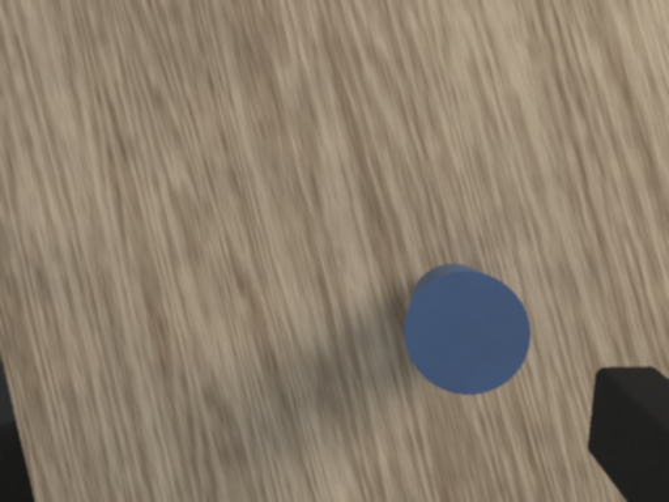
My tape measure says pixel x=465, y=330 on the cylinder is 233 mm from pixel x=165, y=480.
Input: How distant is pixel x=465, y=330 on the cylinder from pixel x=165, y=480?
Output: 233 mm.
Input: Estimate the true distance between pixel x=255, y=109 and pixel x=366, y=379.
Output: 174 mm.
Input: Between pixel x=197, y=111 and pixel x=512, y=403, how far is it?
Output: 253 mm.
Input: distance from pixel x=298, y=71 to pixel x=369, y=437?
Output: 220 mm.
